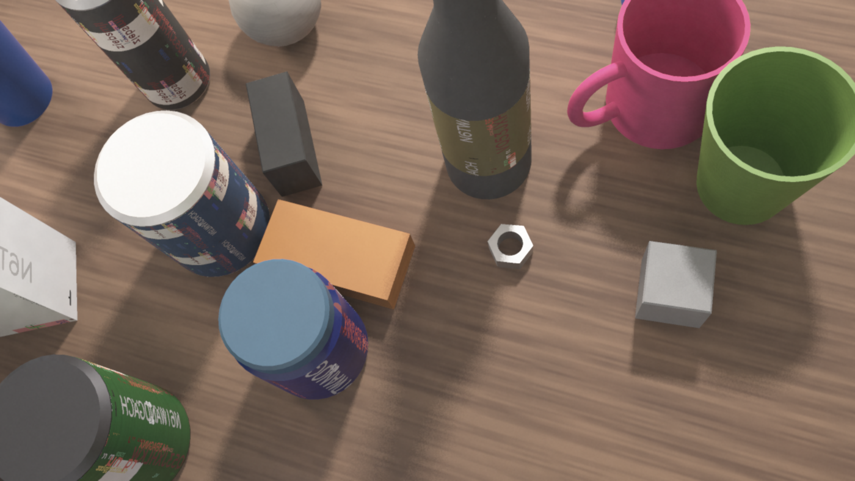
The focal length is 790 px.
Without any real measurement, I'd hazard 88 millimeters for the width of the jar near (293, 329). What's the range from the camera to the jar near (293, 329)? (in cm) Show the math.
Physical size: about 6.6 cm
Edges: (267, 381), (321, 275)
Apparent size = sqrt((321 - 267)^2 + (381 - 275)^2) = 119 px
Distance from the camera = focal length * physical size / apparent size = 790 * 6.6 / 119 = 43.8 cm
